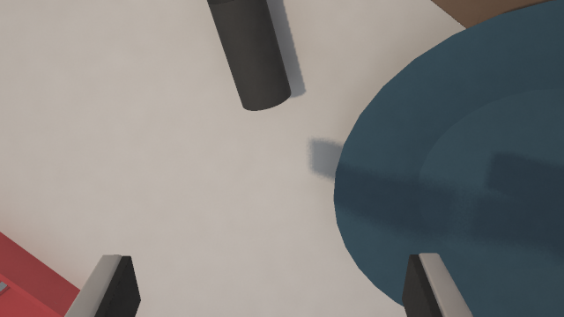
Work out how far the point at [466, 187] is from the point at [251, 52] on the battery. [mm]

Around 111 mm.

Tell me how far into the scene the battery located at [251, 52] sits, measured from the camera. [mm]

Around 163 mm.

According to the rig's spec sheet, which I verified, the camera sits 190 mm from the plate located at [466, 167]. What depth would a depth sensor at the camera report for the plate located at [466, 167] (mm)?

190 mm.

